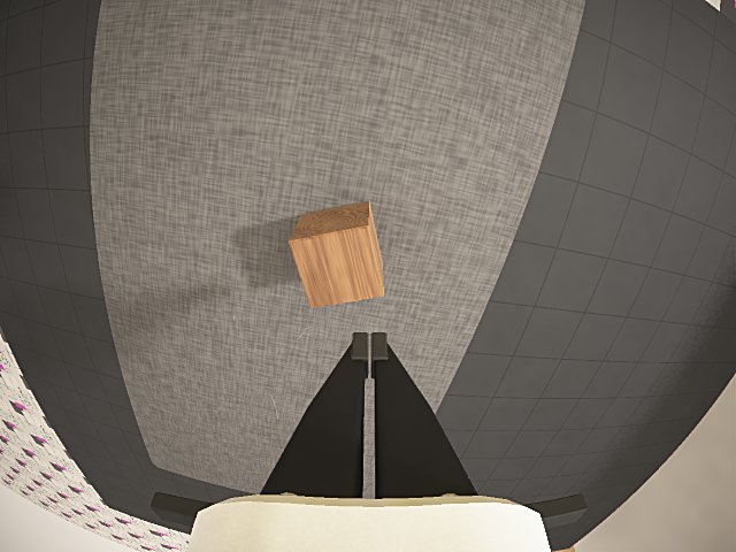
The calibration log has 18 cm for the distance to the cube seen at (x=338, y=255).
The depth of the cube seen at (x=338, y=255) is 18 cm.
